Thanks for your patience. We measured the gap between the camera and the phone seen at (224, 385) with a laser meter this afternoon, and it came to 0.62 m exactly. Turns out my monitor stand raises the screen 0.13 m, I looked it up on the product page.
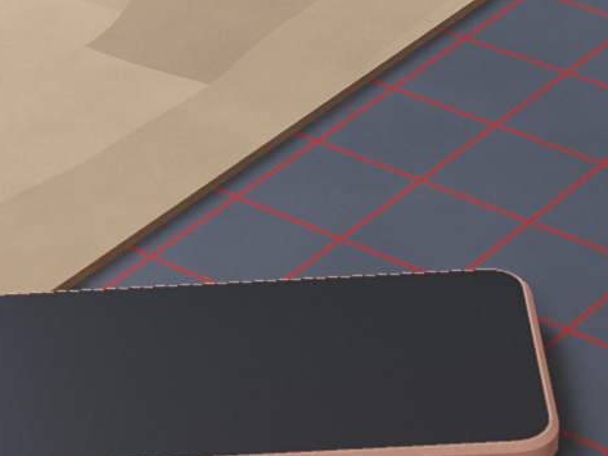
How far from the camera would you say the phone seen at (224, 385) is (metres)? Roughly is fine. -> 0.62 m
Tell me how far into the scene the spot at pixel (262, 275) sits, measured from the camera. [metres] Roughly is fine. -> 0.68 m
